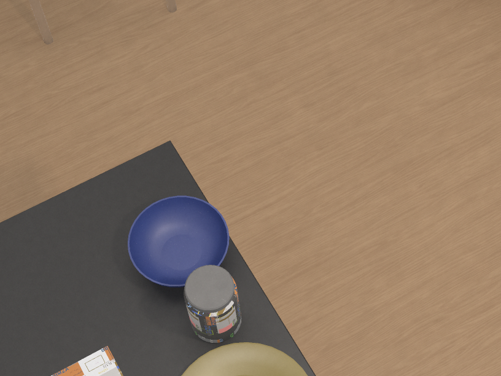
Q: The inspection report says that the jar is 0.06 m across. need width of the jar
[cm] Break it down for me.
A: Actual size: about 6.0 cm (your figure)
No estimate is needed, so the answer is 6.0 cm.
